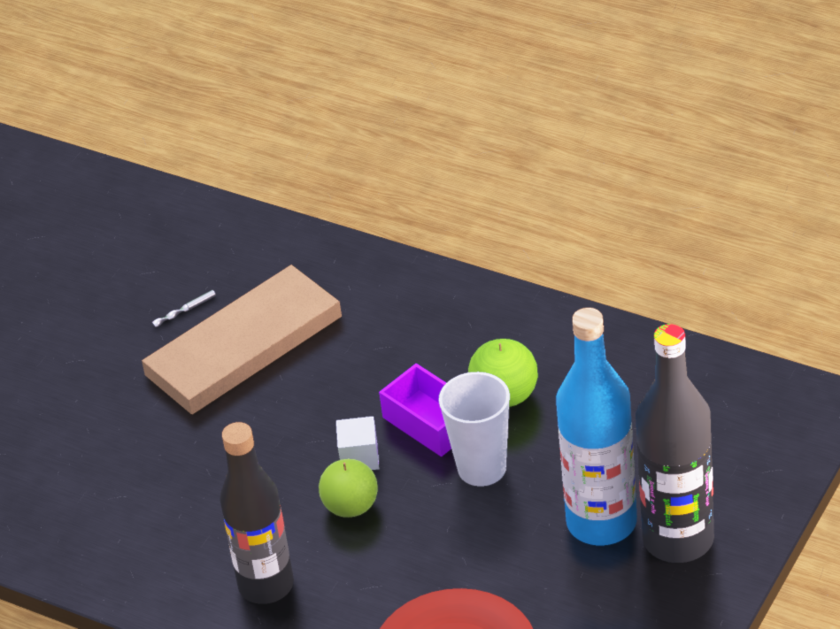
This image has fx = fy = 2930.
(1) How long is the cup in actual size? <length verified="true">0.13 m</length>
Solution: 0.13 m
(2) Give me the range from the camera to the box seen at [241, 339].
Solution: approximately 3.52 m
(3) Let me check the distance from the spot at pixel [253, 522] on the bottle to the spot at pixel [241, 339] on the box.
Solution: approximately 0.41 m
